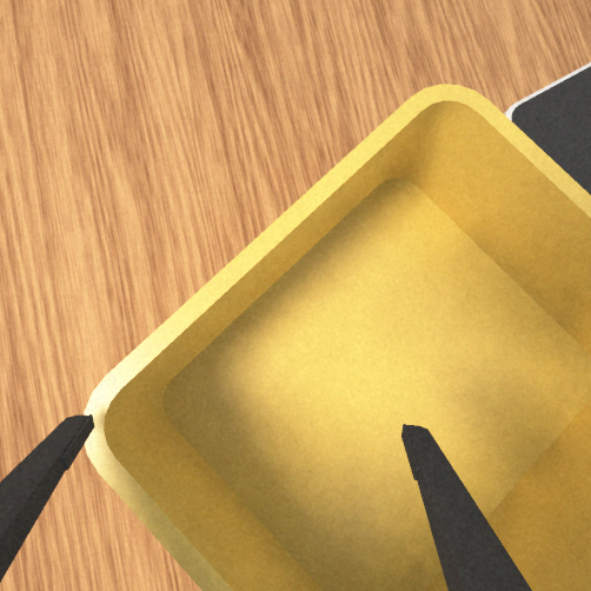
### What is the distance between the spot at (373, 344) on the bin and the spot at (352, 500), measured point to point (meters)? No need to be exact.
about 0.06 meters

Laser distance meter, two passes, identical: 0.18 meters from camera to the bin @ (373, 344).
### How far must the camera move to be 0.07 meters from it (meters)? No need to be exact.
0.11 meters

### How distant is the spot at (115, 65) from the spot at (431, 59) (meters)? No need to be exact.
about 0.14 meters

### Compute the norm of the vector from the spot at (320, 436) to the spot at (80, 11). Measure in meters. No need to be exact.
about 0.21 meters

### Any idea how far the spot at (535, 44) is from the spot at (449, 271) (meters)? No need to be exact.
about 0.12 meters

